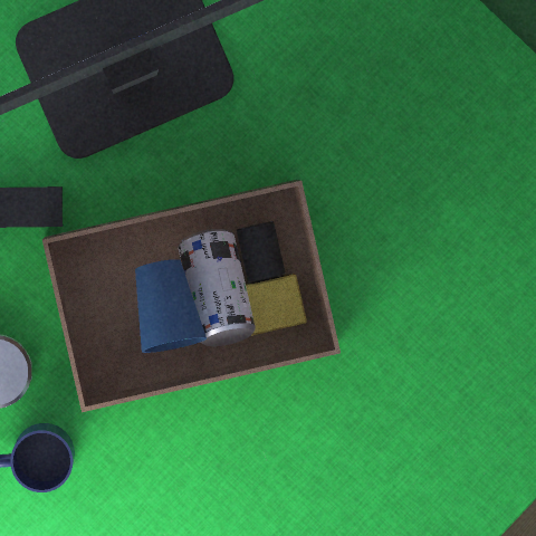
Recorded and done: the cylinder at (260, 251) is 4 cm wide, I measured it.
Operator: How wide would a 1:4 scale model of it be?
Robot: 1 cm.
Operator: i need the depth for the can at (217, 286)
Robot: About 339 cm.
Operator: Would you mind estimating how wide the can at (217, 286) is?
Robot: About 6 cm.
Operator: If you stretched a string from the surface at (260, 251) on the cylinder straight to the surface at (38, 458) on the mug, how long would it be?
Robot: About 32 cm.
